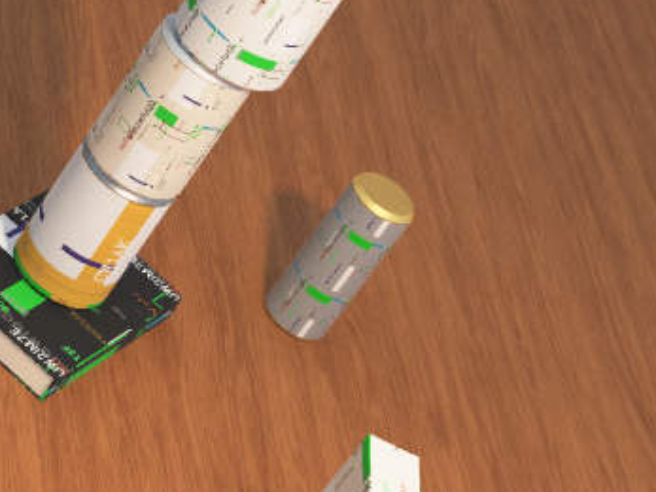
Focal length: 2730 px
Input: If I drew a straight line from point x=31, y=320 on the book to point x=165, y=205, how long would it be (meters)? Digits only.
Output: 0.12
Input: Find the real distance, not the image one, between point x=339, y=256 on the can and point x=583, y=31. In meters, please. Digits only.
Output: 0.81
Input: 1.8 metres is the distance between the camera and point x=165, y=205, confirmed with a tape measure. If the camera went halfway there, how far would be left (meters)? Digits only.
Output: 0.9
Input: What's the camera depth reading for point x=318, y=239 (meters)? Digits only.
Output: 1.97
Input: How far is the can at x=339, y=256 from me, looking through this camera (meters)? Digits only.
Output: 1.96
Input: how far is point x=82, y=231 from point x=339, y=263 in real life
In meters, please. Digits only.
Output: 0.24
